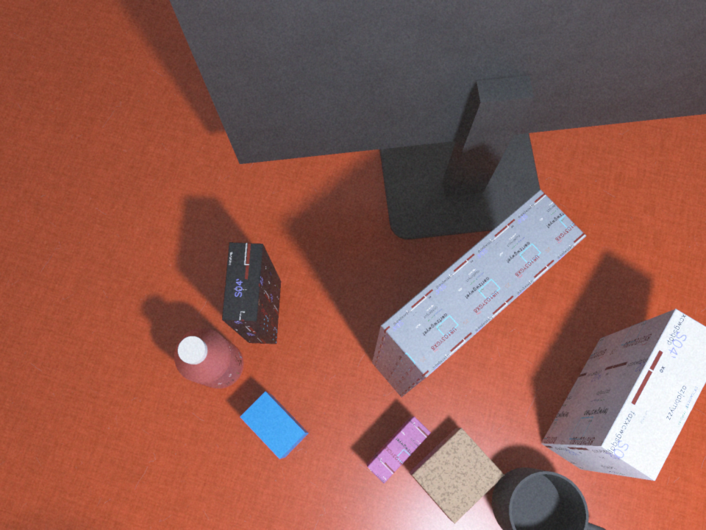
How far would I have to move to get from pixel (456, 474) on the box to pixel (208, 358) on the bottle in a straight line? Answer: The 3D distance between pixel (456, 474) on the box and pixel (208, 358) on the bottle comes to 329 millimetres.
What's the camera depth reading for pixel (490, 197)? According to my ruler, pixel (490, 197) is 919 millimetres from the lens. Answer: The depth at pixel (490, 197) is 919 millimetres.
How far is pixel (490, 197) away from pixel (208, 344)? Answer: The 3D distance between pixel (490, 197) and pixel (208, 344) comes to 443 millimetres.
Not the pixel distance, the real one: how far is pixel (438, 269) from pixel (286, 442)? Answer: The direct distance between pixel (438, 269) and pixel (286, 442) works out to 313 millimetres.
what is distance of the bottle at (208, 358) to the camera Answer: The depth of the bottle at (208, 358) is 739 millimetres.
